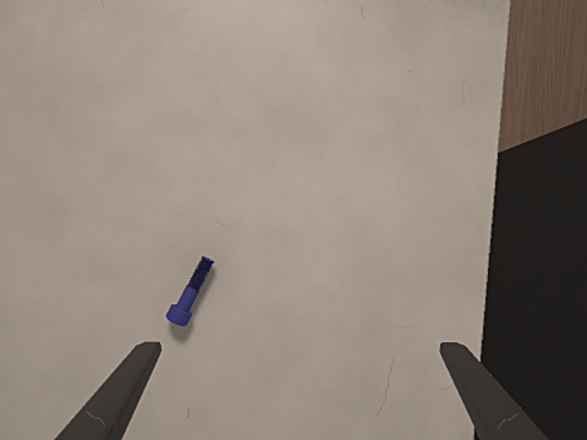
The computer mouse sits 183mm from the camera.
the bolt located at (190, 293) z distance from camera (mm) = 210
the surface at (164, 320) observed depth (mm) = 217
